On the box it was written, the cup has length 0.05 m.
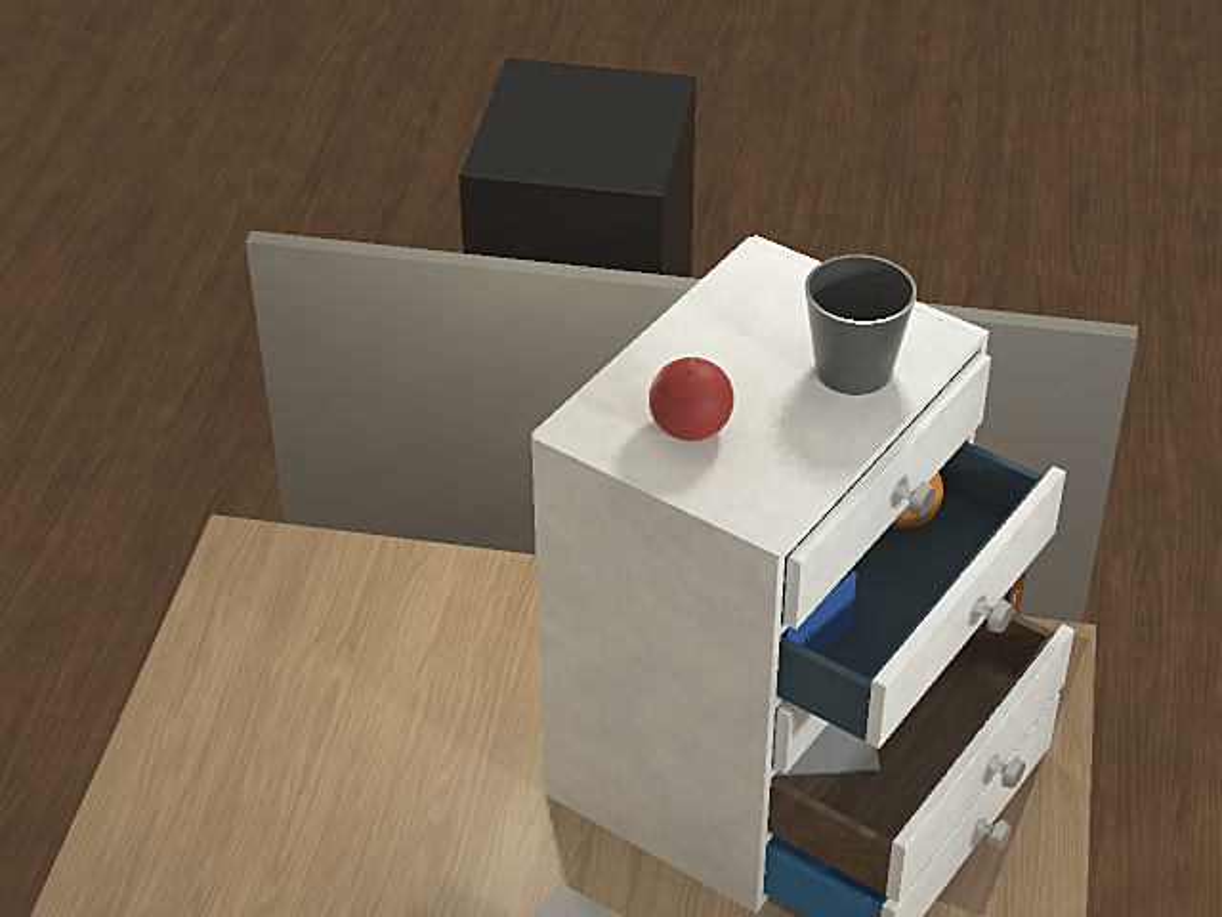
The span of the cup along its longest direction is 0.05 m.
